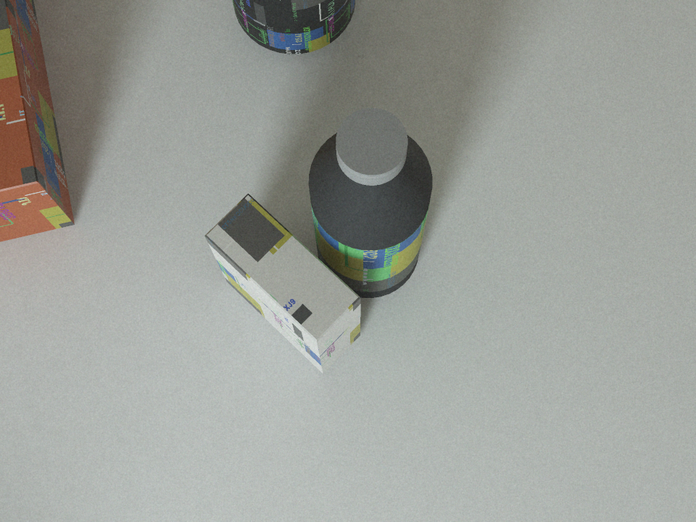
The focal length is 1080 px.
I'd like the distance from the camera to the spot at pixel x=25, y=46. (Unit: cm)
59 cm.

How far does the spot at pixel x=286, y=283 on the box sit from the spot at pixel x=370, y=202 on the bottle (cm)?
6 cm.

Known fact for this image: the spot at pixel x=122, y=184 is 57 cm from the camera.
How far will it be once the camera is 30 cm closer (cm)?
27 cm.

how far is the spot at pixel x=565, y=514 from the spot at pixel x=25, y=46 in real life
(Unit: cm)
35 cm.

